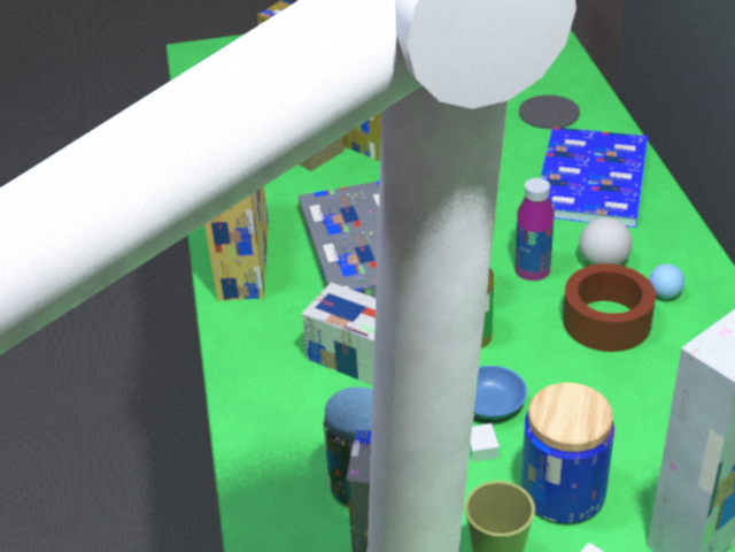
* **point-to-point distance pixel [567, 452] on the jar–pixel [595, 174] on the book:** 24 in
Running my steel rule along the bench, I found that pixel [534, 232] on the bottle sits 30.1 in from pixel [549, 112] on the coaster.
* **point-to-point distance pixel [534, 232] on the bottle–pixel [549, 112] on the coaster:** 30.1 in
